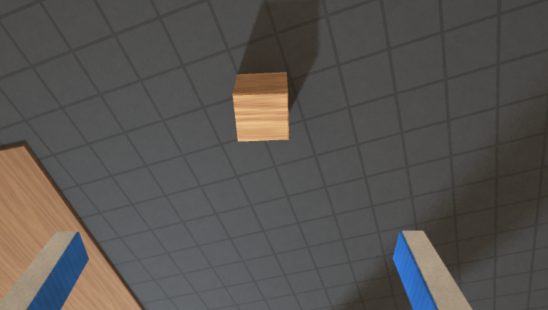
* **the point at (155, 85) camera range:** 9.1 inches.
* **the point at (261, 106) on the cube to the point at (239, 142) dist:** 2.2 inches.
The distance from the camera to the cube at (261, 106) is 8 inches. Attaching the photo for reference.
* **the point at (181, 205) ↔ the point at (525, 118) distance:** 10 inches.
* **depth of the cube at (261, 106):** 8 inches.
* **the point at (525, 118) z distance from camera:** 9.6 inches.
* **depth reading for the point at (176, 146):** 10 inches.
